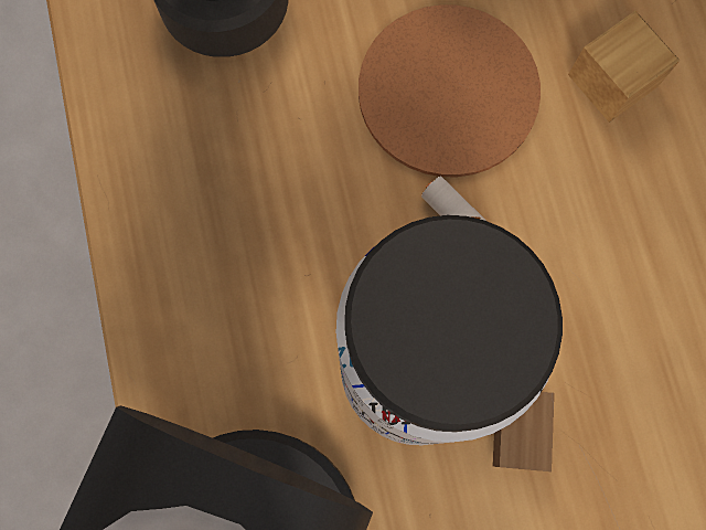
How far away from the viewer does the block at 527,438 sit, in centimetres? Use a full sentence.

Relative to the camera, the block at 527,438 sits at a depth of 38.2 cm.

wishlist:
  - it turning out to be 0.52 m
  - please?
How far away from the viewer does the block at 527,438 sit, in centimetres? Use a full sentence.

Seen from the camera, the block at 527,438 lies at a depth of 38.2 cm.

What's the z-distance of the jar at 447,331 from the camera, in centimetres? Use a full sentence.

The distance between the lens and the jar at 447,331 is 25.9 cm.

